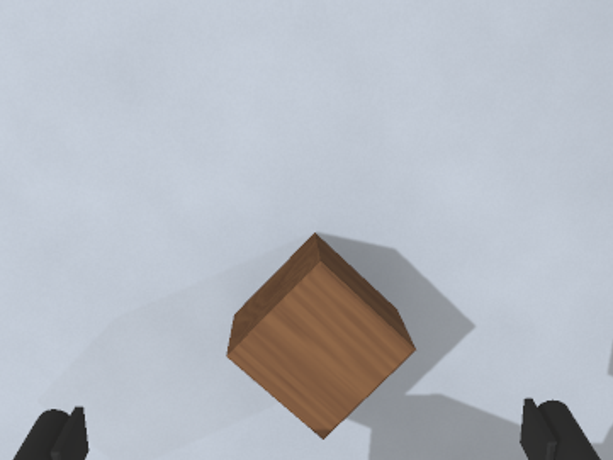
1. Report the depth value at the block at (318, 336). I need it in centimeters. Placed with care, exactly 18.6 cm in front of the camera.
18.6 cm
